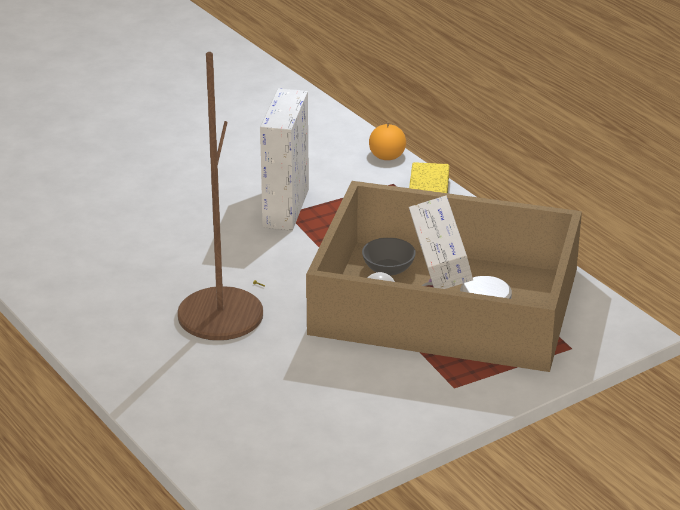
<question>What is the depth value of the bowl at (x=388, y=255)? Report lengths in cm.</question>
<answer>309 cm</answer>
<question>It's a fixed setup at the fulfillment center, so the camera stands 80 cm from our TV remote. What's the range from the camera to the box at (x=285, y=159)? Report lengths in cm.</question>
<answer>310 cm</answer>
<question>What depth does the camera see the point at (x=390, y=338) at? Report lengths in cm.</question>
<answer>288 cm</answer>
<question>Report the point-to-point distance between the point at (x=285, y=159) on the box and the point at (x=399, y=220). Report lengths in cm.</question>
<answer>22 cm</answer>
